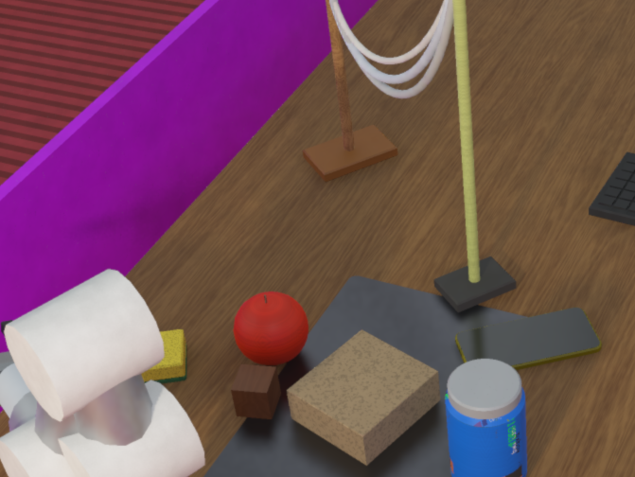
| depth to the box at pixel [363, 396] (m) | 1.369 |
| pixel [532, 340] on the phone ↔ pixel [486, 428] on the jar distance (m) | 0.247 |
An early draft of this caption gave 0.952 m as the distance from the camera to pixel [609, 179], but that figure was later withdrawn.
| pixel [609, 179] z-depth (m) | 1.664 |
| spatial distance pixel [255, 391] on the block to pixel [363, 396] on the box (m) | 0.117 |
